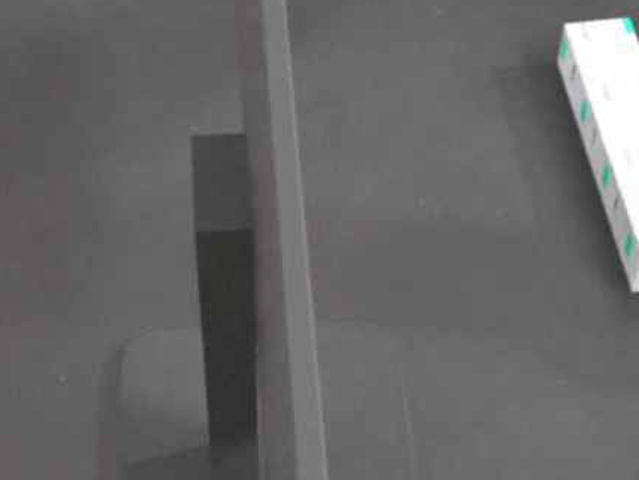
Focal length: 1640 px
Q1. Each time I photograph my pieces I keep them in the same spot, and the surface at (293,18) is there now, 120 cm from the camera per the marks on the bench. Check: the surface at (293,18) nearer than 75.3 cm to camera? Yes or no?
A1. no

